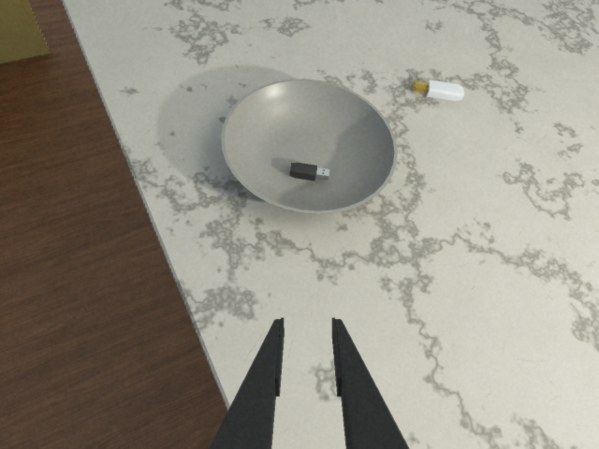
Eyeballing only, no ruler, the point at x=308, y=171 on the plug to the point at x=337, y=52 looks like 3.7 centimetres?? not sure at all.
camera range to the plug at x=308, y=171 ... 40.8 centimetres
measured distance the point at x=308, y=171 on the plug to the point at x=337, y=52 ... 19.4 centimetres
